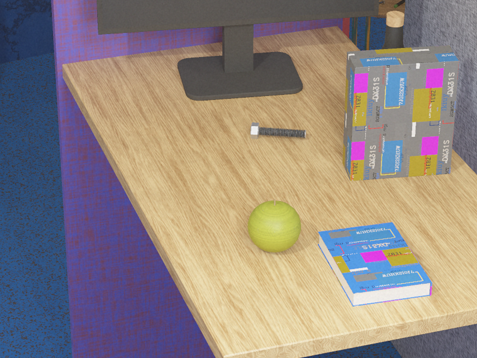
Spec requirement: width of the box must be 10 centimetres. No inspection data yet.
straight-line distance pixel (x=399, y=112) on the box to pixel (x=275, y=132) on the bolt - 26 centimetres.
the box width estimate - 18 centimetres.
